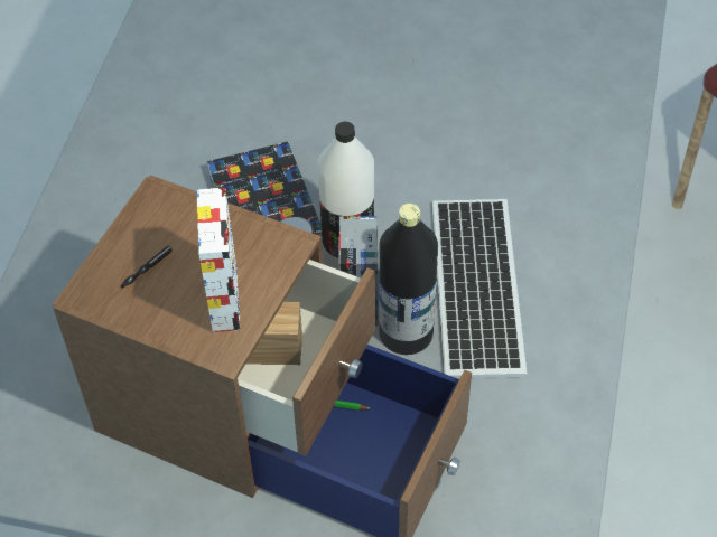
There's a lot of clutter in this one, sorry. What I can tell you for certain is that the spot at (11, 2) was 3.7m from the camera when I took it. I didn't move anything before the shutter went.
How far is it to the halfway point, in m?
1.85m
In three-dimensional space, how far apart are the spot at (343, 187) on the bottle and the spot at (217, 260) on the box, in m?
0.43m
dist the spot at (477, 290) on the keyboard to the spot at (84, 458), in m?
0.64m
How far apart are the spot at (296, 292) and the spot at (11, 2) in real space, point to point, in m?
2.18m
